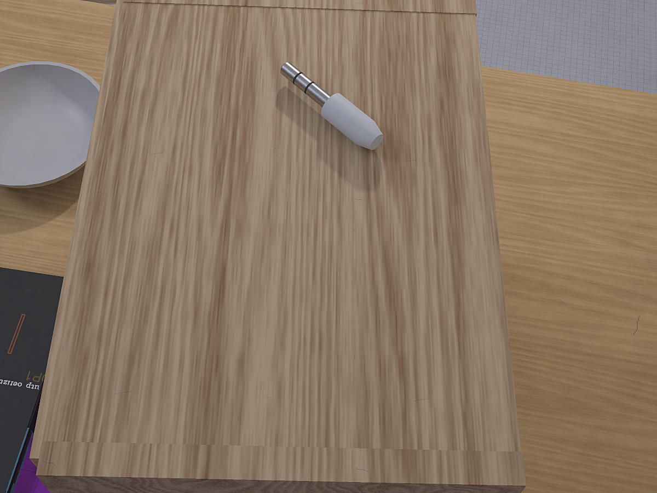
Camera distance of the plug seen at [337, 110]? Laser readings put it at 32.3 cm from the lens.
32.3 cm
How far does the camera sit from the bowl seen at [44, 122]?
Roughly 56.5 cm
